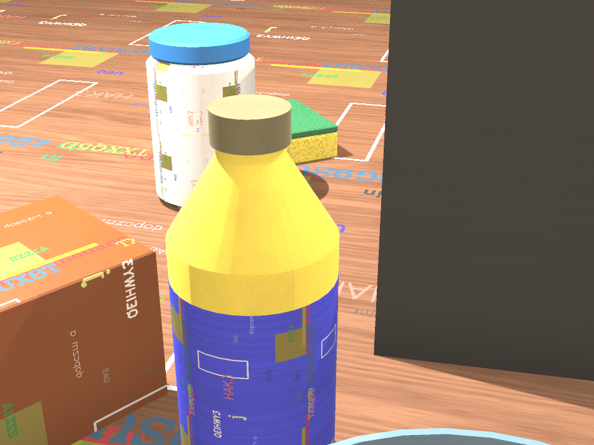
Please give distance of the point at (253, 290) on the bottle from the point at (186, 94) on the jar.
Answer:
30.4 cm.
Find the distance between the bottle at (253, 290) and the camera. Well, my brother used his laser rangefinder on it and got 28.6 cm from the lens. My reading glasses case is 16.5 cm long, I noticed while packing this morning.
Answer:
28.6 cm.
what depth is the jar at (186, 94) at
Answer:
56.2 cm.
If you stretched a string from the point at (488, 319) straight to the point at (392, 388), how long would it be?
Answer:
6.1 cm.
